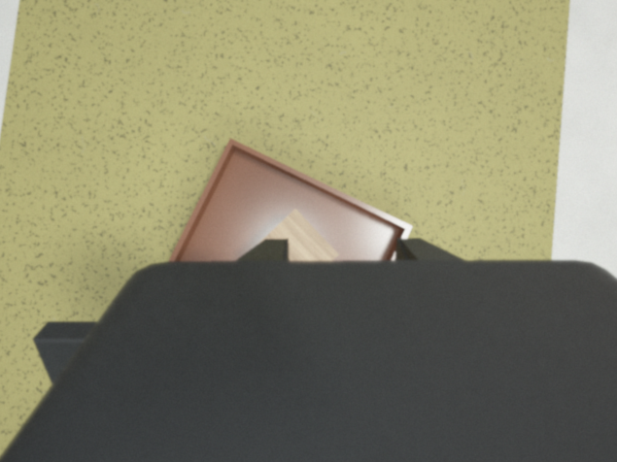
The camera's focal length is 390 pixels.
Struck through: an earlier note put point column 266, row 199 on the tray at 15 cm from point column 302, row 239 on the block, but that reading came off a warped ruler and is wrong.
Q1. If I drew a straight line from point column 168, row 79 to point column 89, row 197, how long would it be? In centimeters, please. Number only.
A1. 9.7

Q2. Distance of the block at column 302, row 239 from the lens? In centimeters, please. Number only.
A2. 23.2

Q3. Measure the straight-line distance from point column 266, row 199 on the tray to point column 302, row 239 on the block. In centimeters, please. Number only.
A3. 5.2

